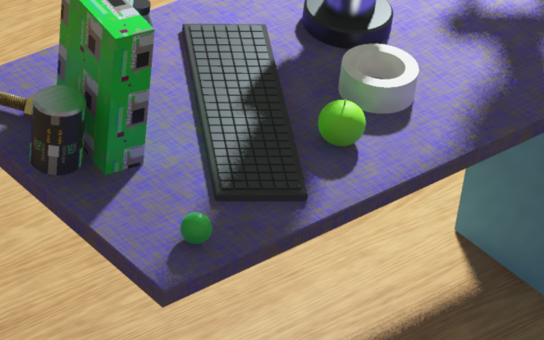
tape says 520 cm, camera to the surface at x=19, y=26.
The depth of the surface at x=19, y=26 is 520 cm.
